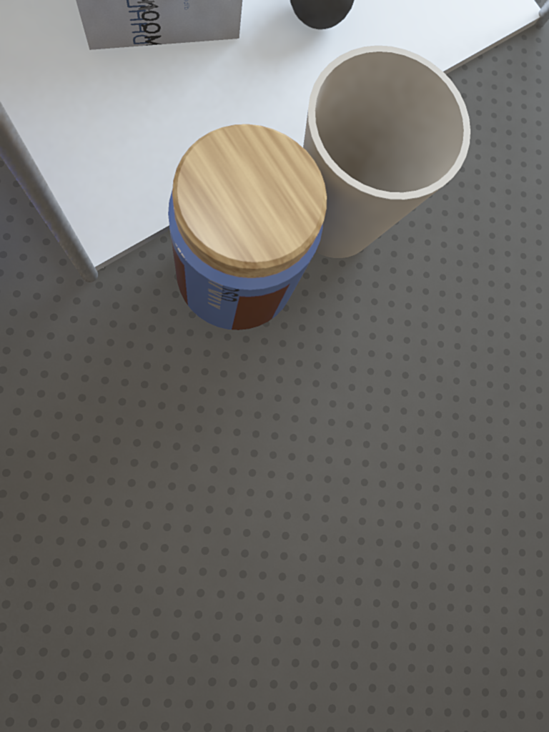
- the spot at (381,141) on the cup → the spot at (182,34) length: 0.136 m
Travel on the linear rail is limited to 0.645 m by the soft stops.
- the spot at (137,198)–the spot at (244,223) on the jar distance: 0.119 m
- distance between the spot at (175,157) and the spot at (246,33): 0.094 m
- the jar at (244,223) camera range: 0.204 m
